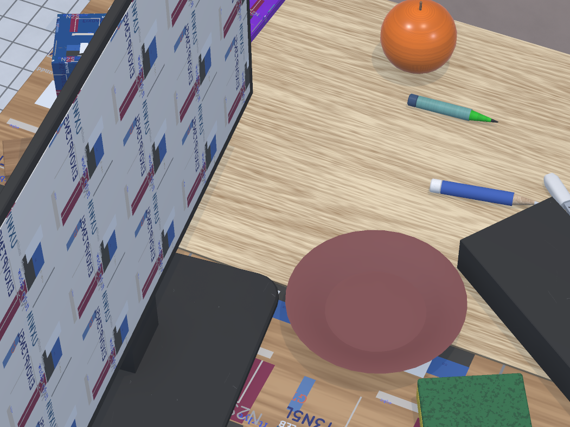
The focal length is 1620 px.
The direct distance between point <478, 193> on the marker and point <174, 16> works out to 0.41 m.
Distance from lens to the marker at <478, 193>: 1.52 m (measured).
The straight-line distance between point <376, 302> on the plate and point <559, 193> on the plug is 0.21 m.
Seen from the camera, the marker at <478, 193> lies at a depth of 1.52 m.
